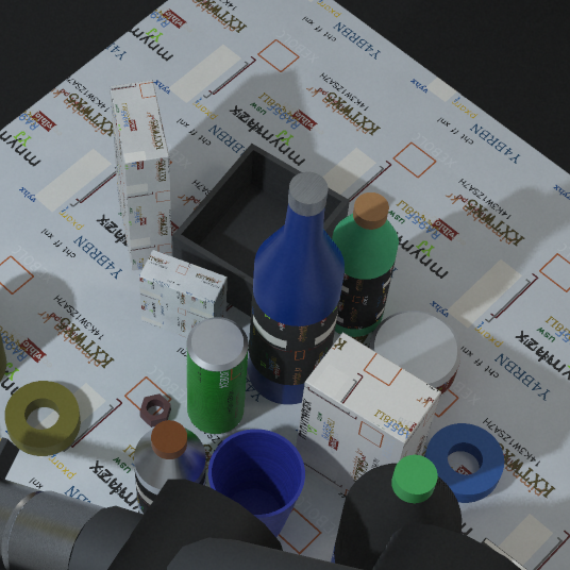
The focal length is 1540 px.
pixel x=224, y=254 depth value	1.51 metres
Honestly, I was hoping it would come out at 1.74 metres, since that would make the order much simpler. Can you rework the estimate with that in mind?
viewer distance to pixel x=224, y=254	1.51 metres
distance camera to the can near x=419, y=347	1.43 metres
